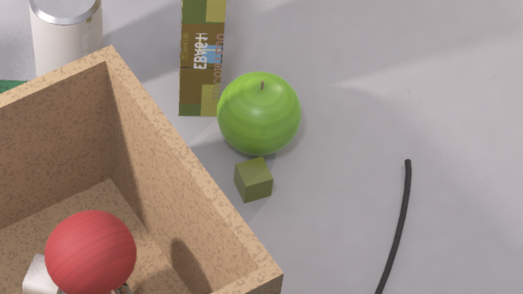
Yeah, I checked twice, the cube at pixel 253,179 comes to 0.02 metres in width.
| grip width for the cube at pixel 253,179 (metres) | 0.02 |
